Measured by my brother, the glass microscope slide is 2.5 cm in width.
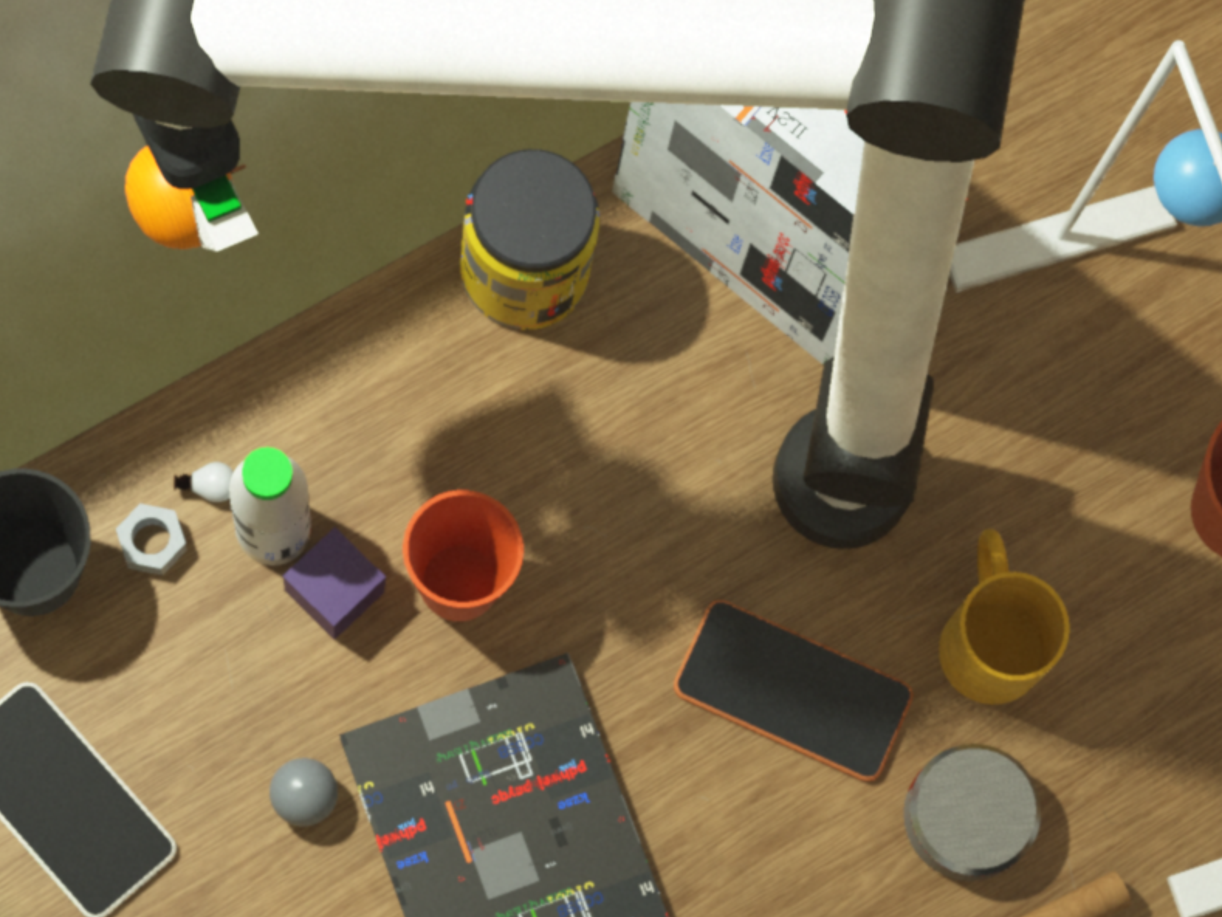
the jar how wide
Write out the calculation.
Distance ≈ 215.9 cm
Endpoints: (463, 226), (594, 252)
Span in pixels = sqrt((594 - 463)^2 + (252 - 226)^2) = 134 px
Focal length ≈ 3440 px
True span = distance * span in pixels / focal length = 215.9 * 134 / 3440 = 8.4 cm
